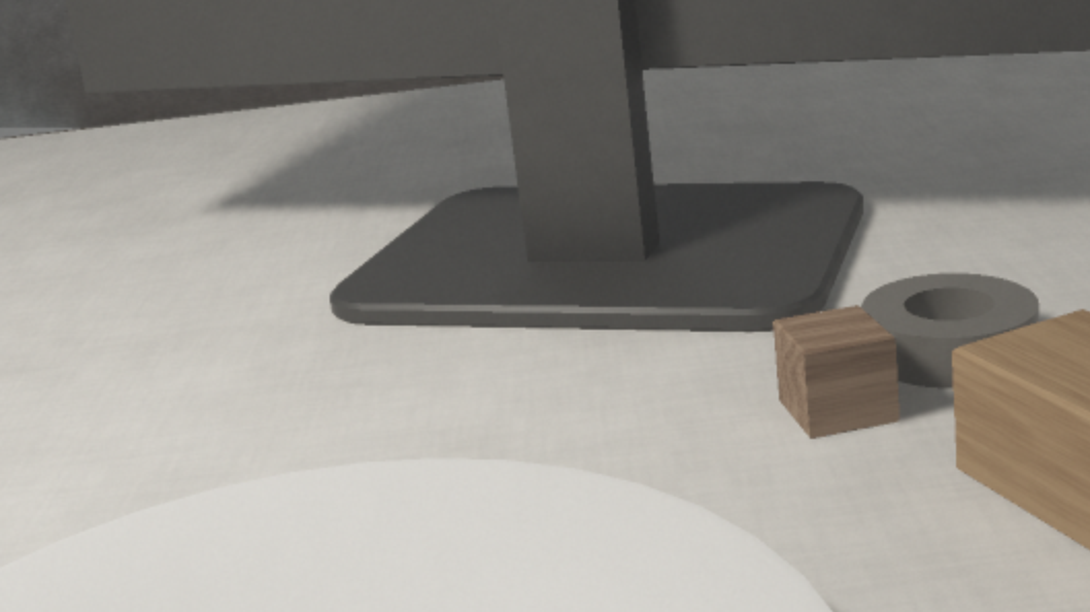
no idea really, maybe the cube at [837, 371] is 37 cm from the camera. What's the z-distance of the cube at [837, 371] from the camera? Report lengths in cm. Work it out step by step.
Actual size ≈ 4.2 cm
Edge pixels: (778, 382), (896, 360)
Size in pixels = √((896 − 778)² + (382 − 360)²) = 120 px
Focal length ≈ 1460 px
Distance = focal length × actual size ÷ size in pixels = 1460 × 4.2 ÷ 120 = 51.1 cm
